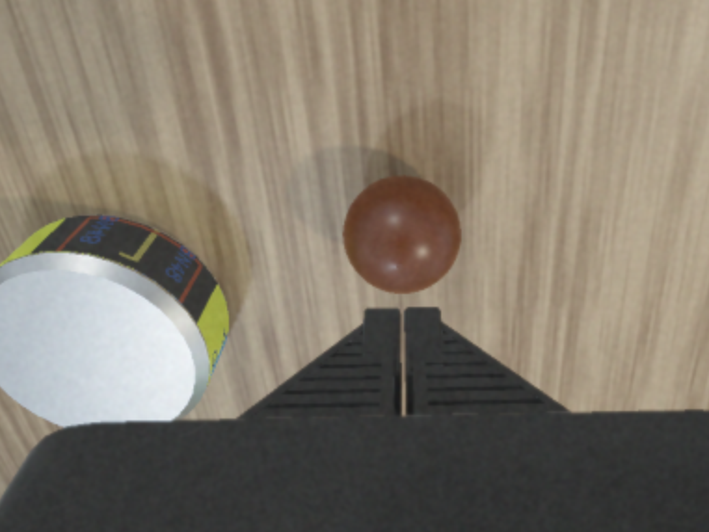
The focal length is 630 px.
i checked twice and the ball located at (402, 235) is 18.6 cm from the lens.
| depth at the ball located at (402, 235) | 18.6 cm |
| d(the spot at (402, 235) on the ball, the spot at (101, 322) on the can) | 10.7 cm |
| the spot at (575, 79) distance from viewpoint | 19.1 cm |
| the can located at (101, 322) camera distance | 21.9 cm |
